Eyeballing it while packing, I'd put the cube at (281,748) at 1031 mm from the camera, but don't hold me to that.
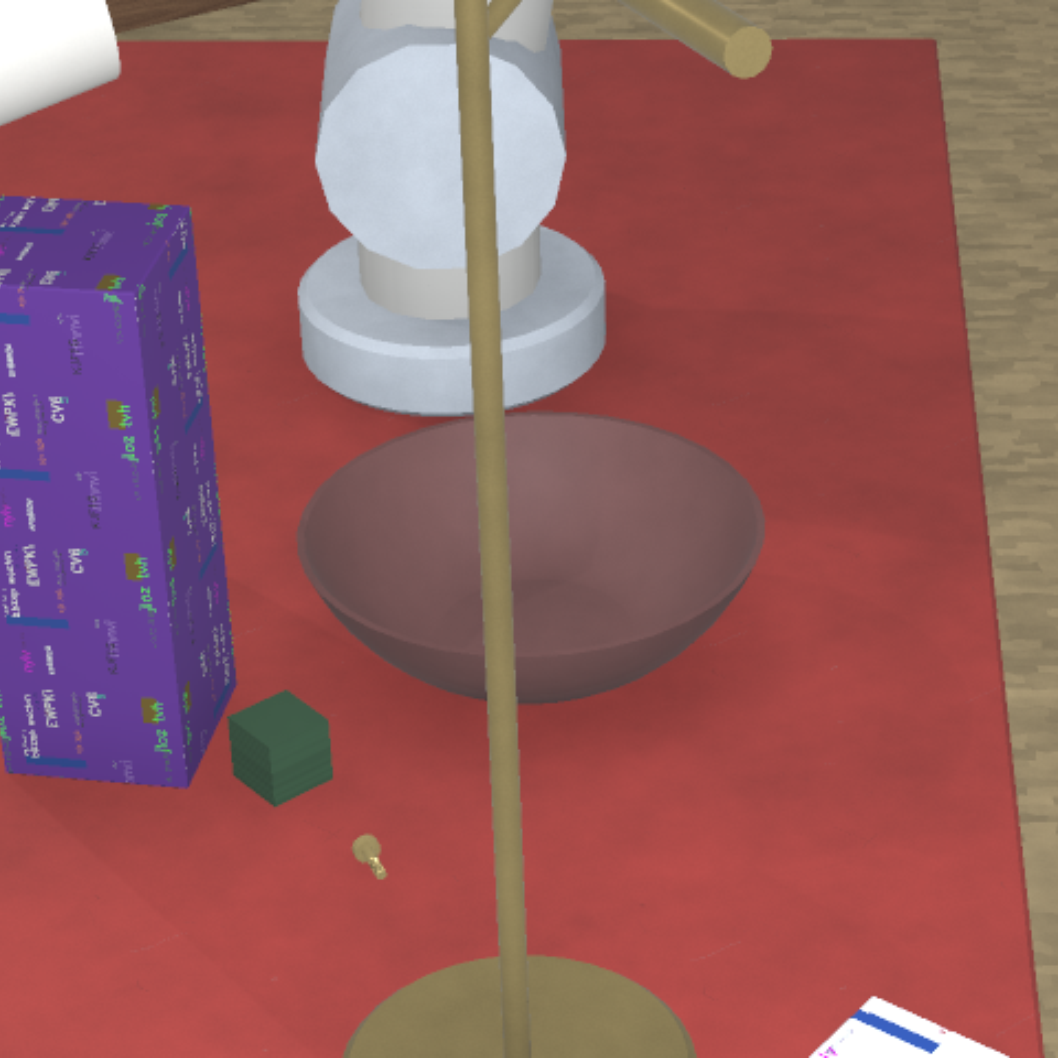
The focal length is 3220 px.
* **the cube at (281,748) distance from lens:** 1165 mm
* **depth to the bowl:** 1303 mm
